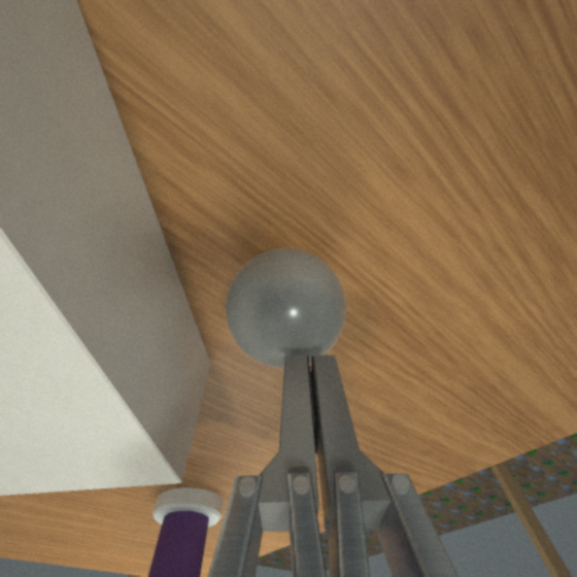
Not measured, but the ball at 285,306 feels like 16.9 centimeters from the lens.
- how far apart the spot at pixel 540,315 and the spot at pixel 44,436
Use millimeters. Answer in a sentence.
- I get 317 mm.
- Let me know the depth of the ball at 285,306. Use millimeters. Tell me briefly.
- Around 129 mm.
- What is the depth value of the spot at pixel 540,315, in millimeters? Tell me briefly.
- Around 216 mm.
